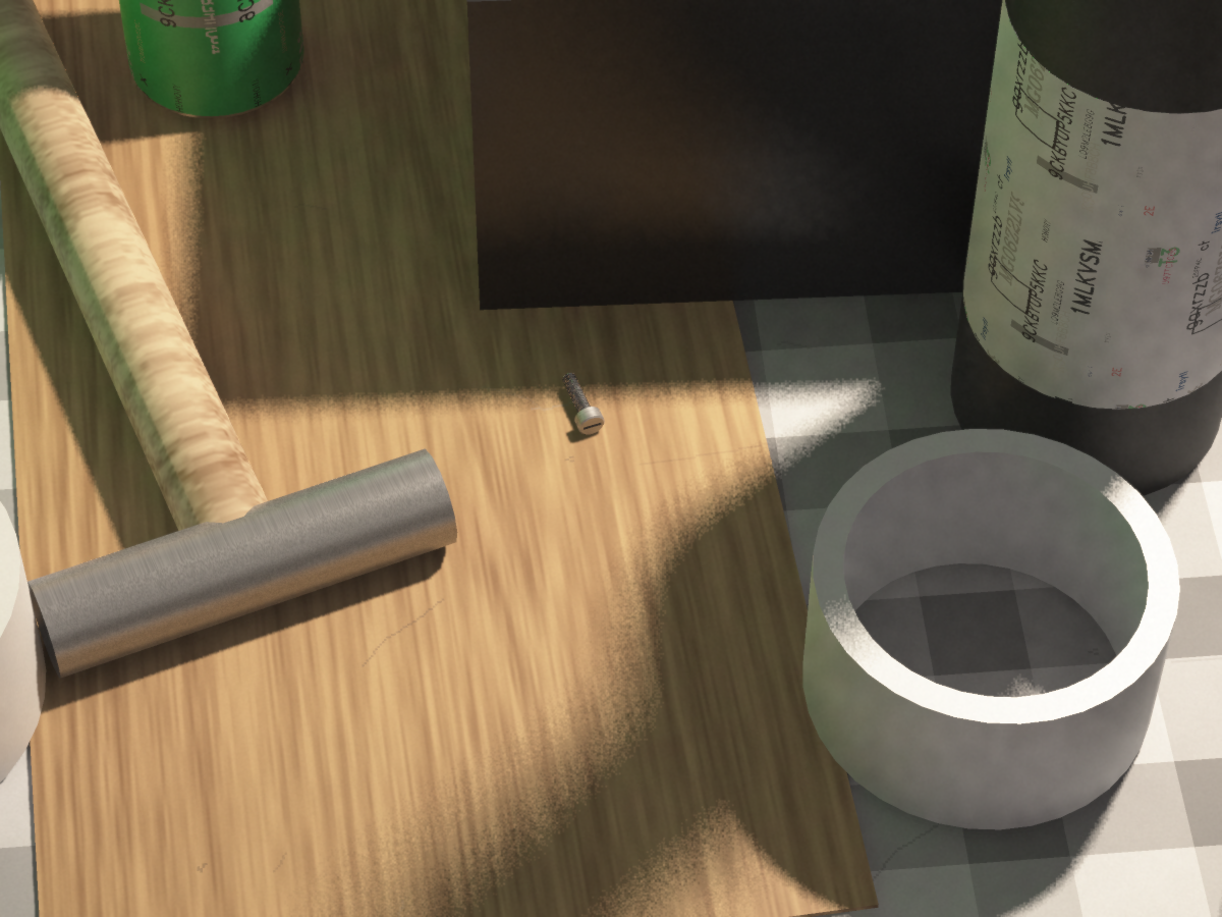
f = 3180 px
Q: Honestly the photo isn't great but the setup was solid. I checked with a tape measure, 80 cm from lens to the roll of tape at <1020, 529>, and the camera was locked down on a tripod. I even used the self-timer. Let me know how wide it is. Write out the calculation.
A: Depth ≈ 80.0 cm, as given
Opposite edges: (809, 599), (1165, 658)
Size in the image = √((1165 - 809)² + (658 - 599)²) = 361 px
Actual size = depth · size in the image / focal length = 80.0 · 361 / 3180 = 9.1 cm
